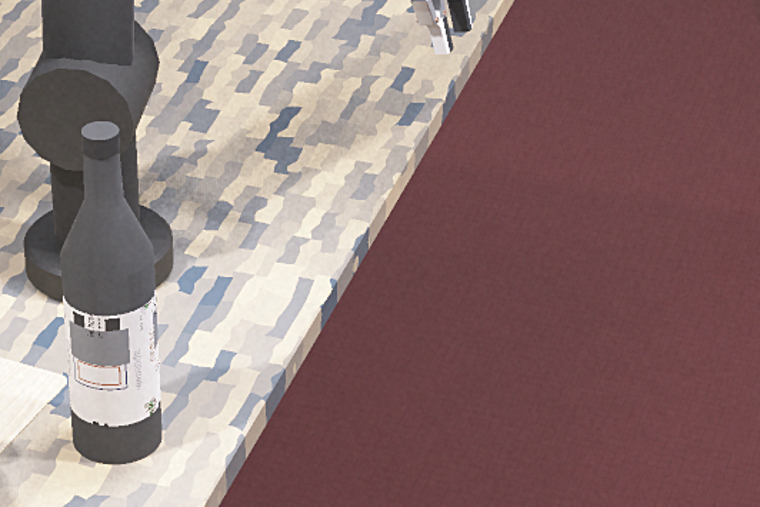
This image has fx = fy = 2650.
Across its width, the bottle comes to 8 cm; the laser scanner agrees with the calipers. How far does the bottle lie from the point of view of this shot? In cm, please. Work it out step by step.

Actual span ≈ 8.0 cm, as given
Endpoints: (63, 295), (155, 290)
Apparent span = √((155 − 63)² + (295 − 290)²) = 92 px
Depth = focal length × actual span ÷ apparent span = 2650 × 8.0 ÷ 92 = 230.4 cm
